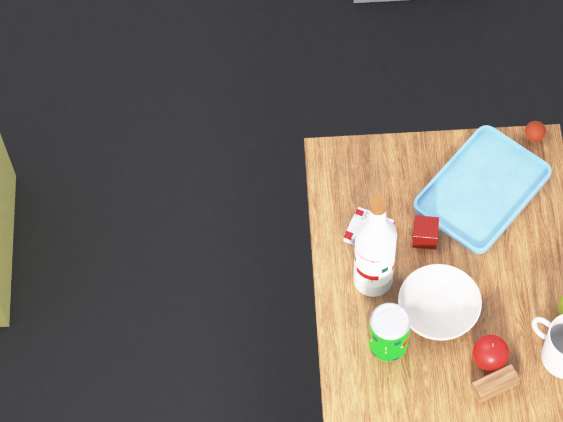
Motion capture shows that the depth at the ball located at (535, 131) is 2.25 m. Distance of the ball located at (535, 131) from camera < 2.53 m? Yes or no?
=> yes
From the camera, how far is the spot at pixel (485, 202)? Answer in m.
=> 2.22 m
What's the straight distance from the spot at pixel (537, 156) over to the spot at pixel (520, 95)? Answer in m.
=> 0.95 m
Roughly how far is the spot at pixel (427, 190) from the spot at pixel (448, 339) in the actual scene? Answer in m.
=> 0.27 m
